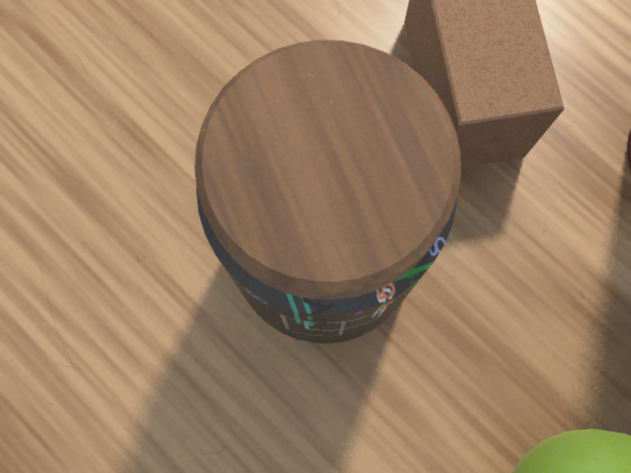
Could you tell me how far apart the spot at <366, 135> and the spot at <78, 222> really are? around 0.147 metres
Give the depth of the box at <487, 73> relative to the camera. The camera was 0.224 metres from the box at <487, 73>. 0.224 metres
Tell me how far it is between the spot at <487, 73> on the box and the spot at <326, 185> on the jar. around 0.095 metres
